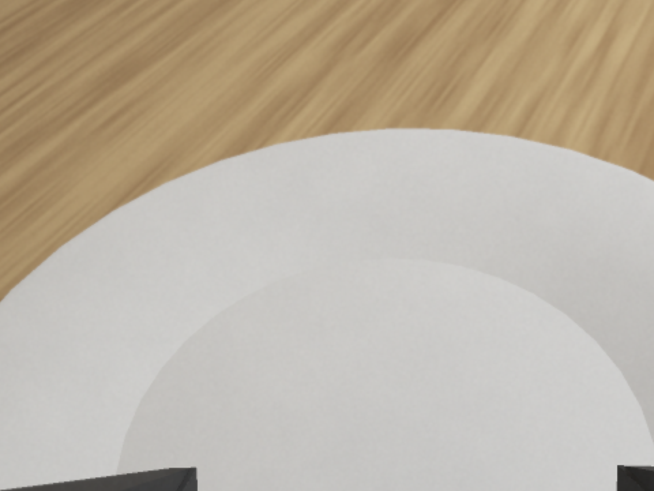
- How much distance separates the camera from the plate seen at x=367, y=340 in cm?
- 21.7 cm
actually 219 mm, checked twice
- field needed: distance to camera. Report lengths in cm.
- 21.9 cm
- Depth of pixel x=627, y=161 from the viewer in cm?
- 27.3 cm
